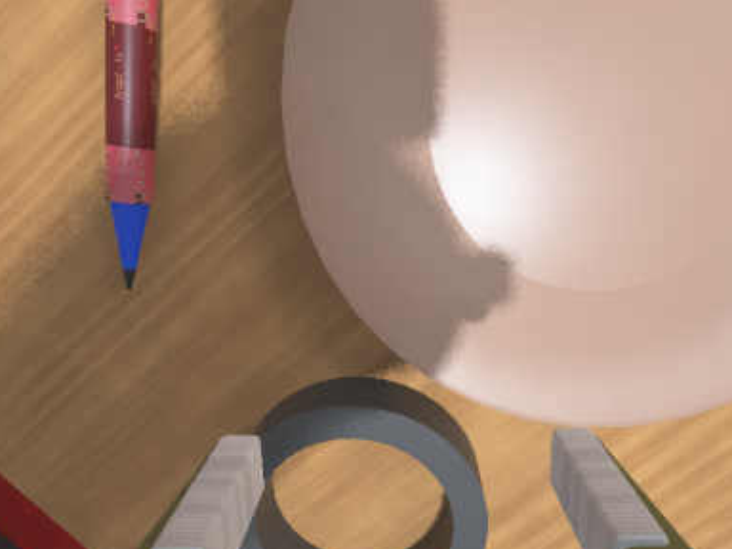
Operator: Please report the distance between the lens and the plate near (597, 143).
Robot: 0.167 m
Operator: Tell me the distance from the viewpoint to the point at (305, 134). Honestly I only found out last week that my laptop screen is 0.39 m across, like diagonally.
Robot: 0.16 m
